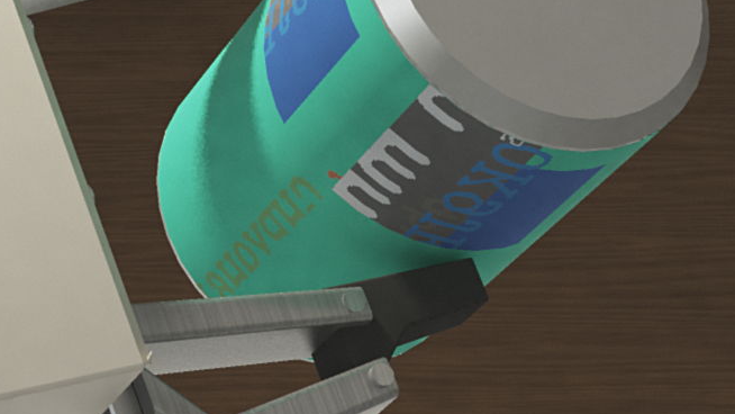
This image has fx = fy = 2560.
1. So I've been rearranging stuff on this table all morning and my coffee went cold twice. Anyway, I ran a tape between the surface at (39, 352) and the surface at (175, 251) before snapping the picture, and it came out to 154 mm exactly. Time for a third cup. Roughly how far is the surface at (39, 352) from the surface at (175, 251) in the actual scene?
154 mm
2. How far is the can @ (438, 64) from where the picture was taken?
605 mm
